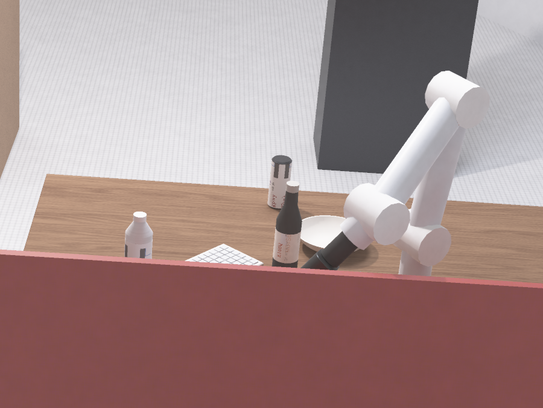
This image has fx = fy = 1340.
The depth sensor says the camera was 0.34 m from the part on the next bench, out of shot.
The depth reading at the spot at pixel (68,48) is 6.27 m.
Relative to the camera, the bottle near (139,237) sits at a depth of 3.04 m.
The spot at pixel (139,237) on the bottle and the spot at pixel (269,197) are 0.53 m apart.
